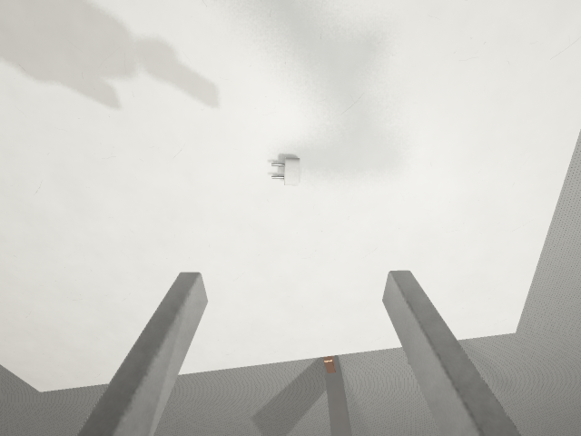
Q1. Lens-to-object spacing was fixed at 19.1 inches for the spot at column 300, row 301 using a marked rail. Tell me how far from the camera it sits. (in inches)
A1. 19.1 inches

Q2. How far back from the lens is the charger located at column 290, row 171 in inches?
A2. 13.1 inches

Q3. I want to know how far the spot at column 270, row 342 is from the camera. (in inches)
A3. 21.8 inches

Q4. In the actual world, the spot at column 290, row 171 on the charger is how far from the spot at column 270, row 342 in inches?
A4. 16.8 inches

